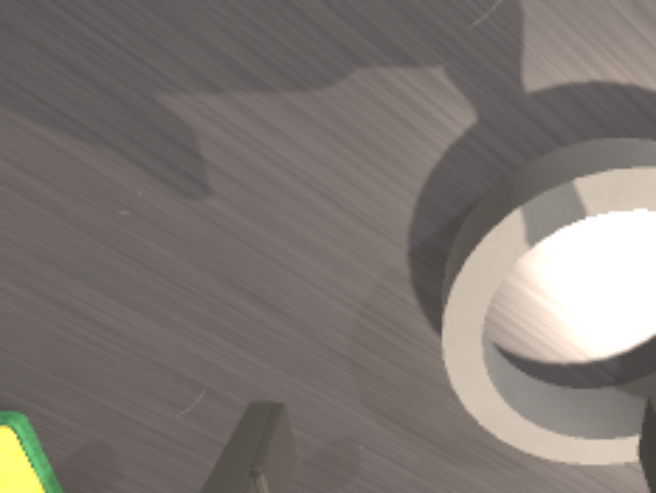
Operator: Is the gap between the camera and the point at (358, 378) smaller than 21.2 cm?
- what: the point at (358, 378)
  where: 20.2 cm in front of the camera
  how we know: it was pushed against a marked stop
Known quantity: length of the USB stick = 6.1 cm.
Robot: Yep
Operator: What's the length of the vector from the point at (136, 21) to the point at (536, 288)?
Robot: About 12.5 cm
